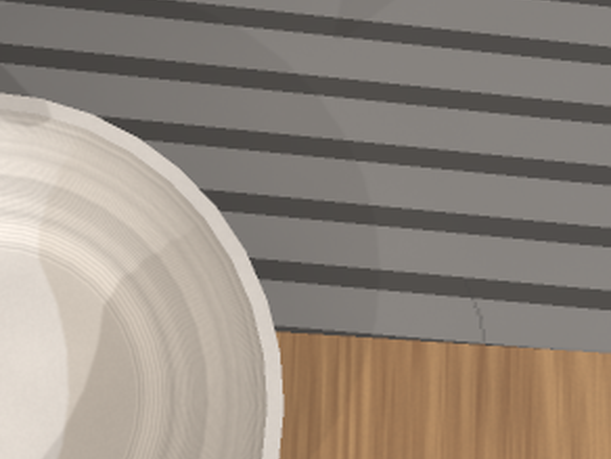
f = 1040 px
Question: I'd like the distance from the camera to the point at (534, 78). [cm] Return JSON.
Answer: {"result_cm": 23.5}

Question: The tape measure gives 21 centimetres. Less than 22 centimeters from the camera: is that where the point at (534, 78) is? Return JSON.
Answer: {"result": true}

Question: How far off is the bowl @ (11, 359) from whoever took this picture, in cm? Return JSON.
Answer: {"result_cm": 18}

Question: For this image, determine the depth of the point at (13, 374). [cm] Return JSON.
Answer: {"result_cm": 18}

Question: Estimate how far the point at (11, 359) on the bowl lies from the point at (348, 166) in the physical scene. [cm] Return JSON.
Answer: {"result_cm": 7.3}

